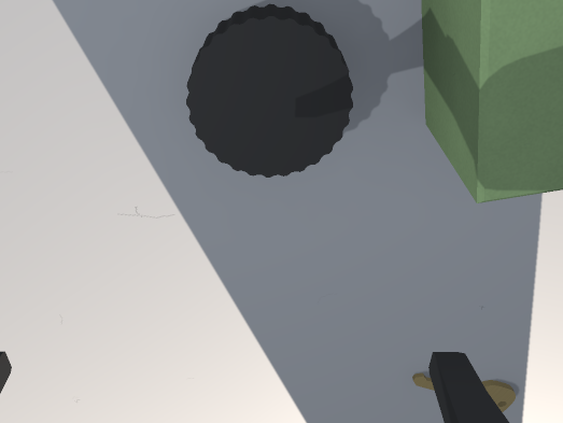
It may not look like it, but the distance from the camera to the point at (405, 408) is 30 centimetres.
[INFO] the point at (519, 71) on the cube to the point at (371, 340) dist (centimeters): 17.2
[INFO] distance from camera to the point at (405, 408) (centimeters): 30
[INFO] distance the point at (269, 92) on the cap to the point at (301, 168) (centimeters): 3.2
